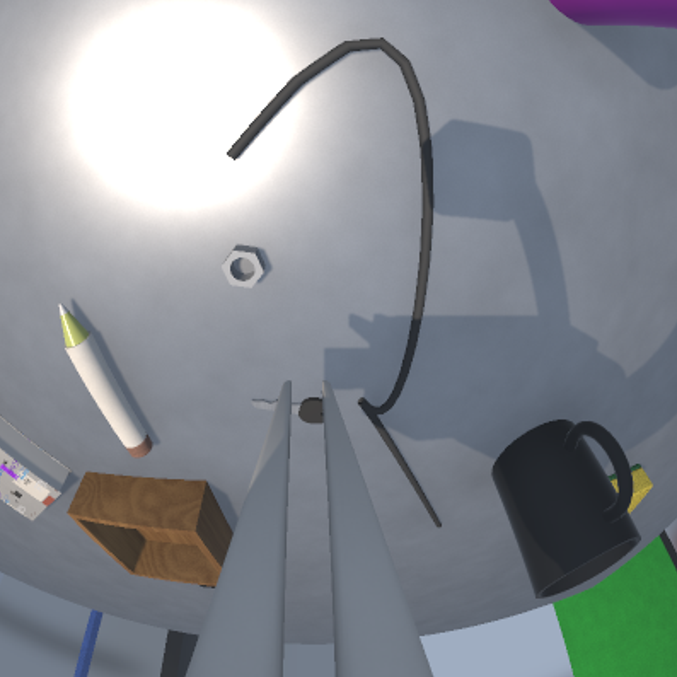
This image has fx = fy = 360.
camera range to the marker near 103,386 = 16.9 cm.
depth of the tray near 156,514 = 21.1 cm.
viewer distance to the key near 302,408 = 20 cm.
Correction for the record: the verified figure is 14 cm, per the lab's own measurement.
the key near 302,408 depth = 14 cm.
